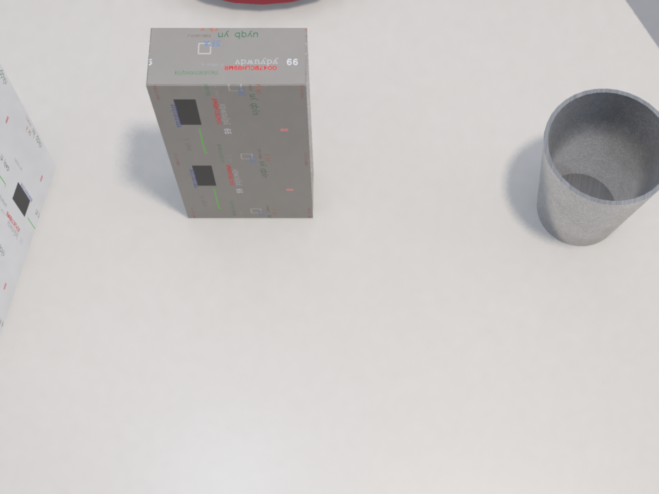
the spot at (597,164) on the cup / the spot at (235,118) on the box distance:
28.9 cm
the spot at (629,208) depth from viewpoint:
68.3 cm
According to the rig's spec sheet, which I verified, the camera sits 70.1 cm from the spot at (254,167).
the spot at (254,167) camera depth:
70.1 cm
